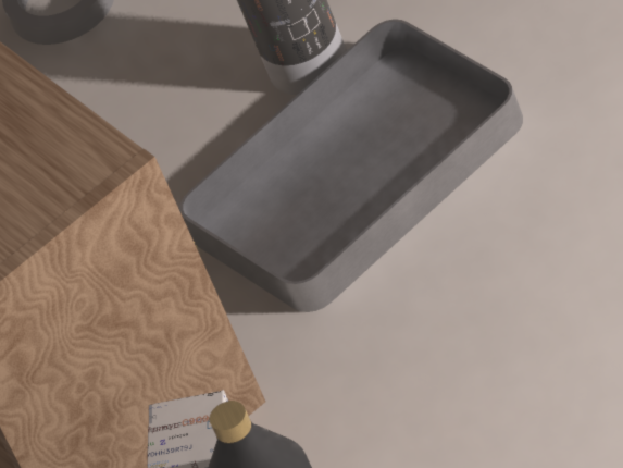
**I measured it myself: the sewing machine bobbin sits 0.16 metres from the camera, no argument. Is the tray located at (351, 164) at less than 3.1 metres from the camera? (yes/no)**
No

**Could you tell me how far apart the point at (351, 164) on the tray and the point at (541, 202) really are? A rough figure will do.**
Measured in 3D, the distance from the point at (351, 164) on the tray to the point at (541, 202) is 0.2 metres.

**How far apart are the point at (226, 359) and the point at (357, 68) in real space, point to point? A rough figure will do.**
From the point at (226, 359) to the point at (357, 68) it is 0.4 metres.

